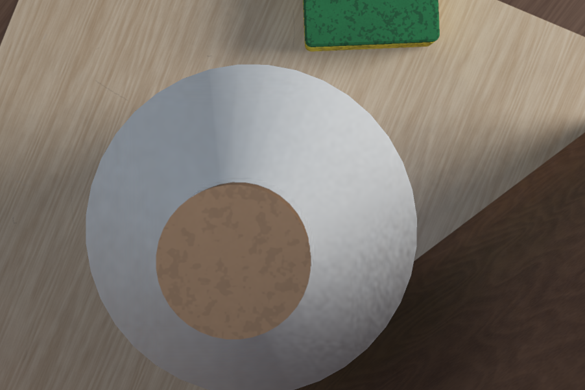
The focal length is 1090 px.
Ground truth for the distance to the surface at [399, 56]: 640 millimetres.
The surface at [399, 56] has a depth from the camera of 640 millimetres.
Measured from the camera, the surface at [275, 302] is 260 millimetres away.
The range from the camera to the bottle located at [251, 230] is 260 millimetres.
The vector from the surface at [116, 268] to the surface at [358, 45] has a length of 314 millimetres.
